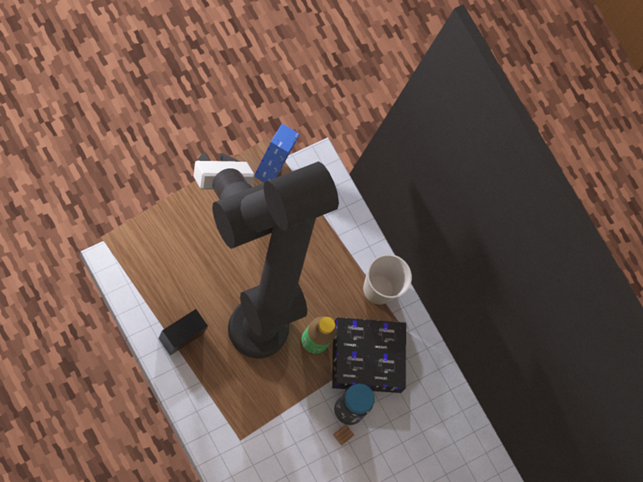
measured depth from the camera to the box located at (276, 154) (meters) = 3.7
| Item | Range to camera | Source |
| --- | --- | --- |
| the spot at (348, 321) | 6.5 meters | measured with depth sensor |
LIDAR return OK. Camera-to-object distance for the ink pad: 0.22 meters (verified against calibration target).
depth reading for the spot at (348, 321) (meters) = 6.5
